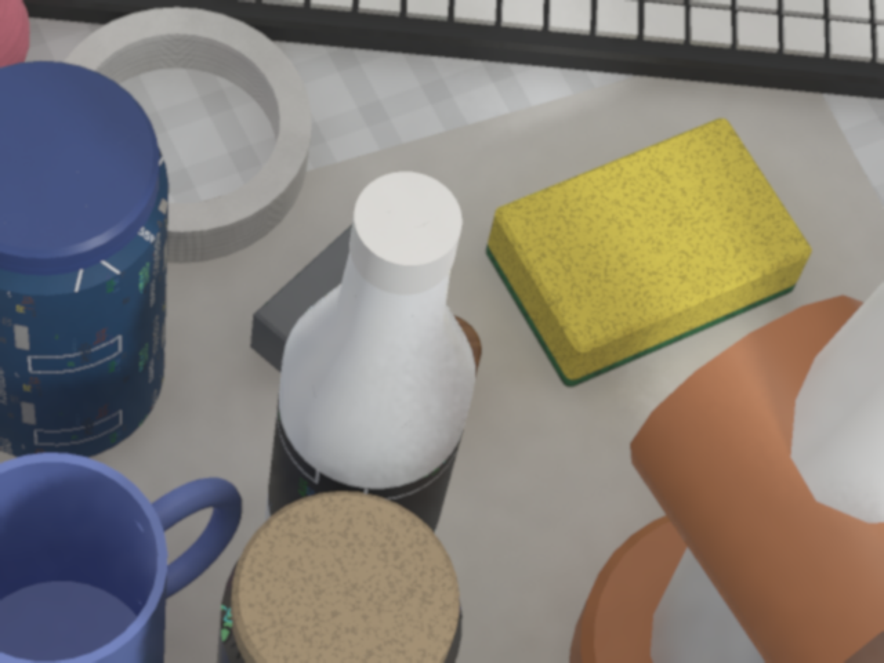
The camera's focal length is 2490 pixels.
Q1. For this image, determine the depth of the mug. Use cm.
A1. Roughly 85cm.

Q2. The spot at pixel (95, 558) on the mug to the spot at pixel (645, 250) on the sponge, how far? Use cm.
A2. Straight line: 23cm.

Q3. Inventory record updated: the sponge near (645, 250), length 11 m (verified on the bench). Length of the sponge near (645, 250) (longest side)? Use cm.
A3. That 11 m doesn't fit this picture. I'd estimate 11cm.

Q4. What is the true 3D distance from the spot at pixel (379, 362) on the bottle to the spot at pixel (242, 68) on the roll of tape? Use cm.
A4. ~27cm

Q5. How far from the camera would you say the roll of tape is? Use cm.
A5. I'd say 96cm.

